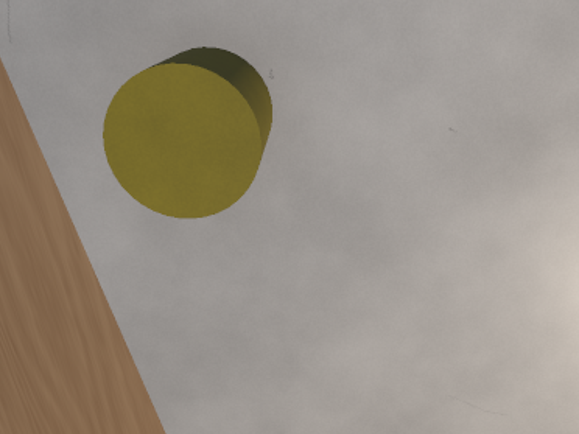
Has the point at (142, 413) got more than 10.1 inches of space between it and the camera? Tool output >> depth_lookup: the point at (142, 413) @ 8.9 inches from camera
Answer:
no
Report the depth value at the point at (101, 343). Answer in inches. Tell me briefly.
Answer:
Depth: 8.5 inches.
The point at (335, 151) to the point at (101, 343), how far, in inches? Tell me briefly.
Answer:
4.2 inches
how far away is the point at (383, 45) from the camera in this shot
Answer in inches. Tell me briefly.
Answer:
It's 7 inches away.
